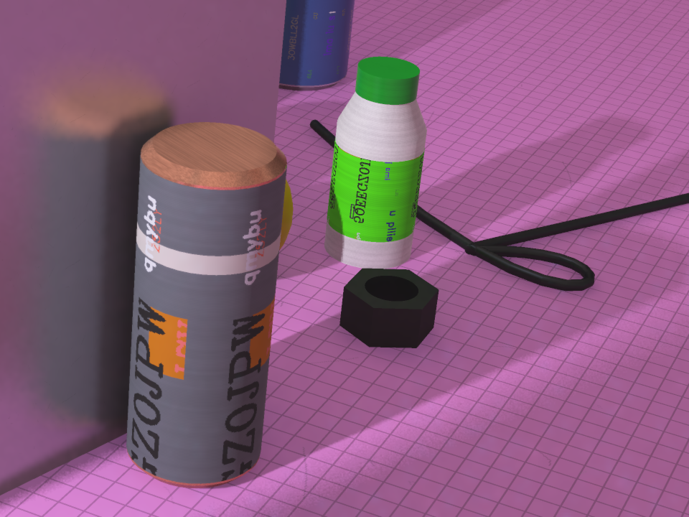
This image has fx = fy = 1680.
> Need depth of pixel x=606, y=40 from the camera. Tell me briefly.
1.182 m or so.
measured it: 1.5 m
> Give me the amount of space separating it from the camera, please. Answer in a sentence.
The camera is 1.5 m from pixel x=606, y=40.
